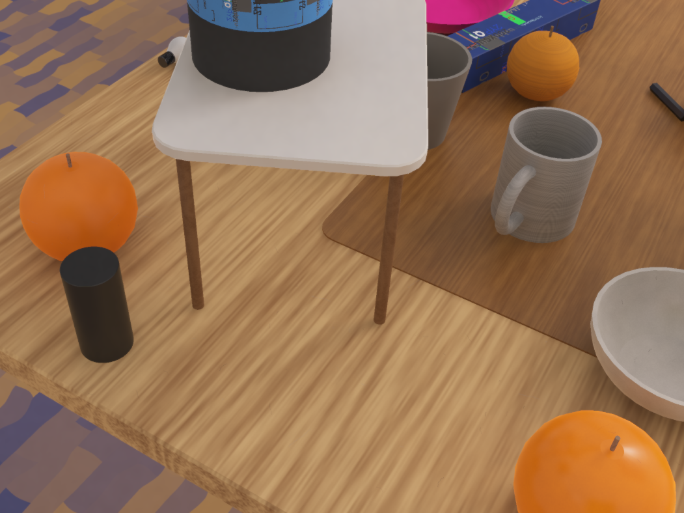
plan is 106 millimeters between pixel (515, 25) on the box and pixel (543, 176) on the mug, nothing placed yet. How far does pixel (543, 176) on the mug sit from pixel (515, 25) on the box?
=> 270 millimeters
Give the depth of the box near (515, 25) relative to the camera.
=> 806 millimeters
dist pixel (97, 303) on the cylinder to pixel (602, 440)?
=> 296 millimeters
